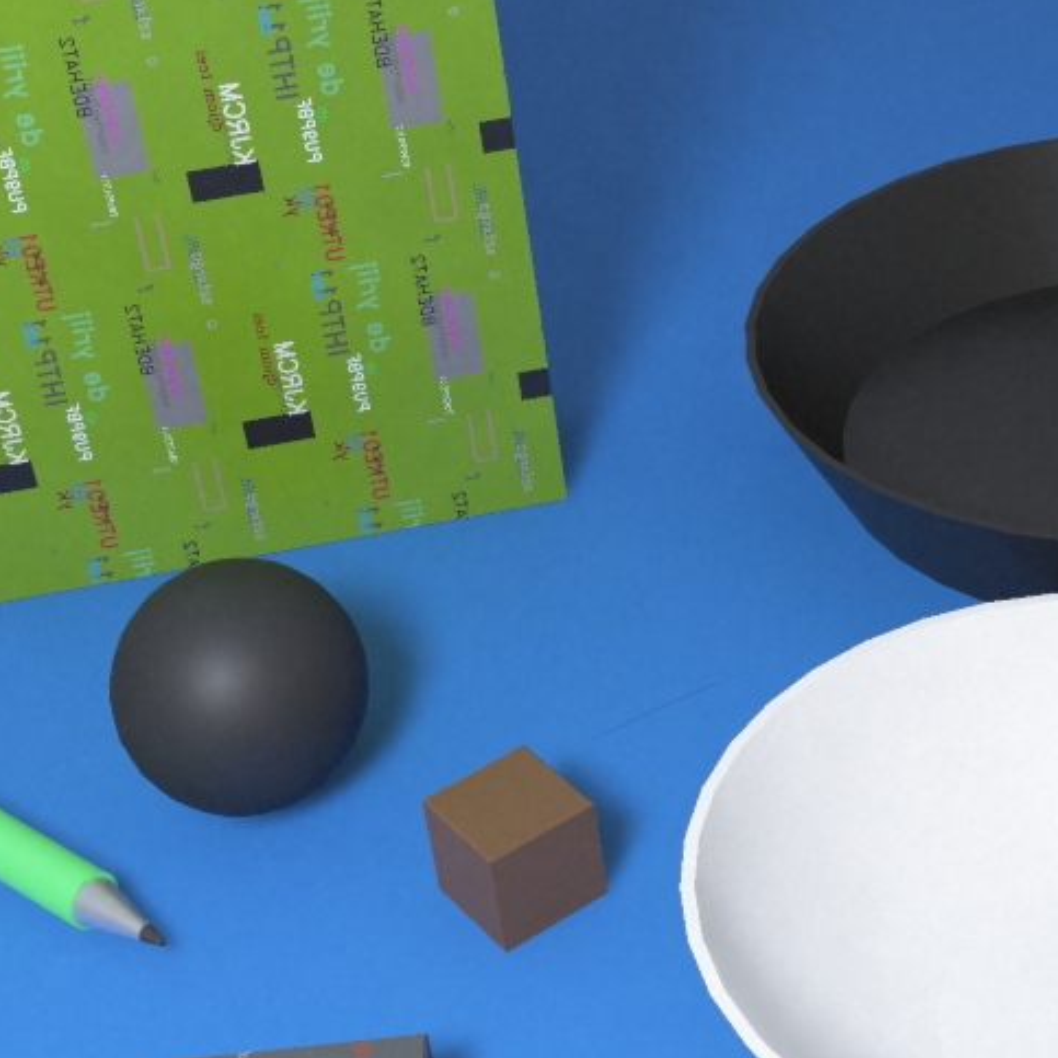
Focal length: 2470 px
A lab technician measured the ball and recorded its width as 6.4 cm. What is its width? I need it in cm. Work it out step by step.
Actual size ≈ 6.4 cm (from the question)
So the width is 6.4 cm.
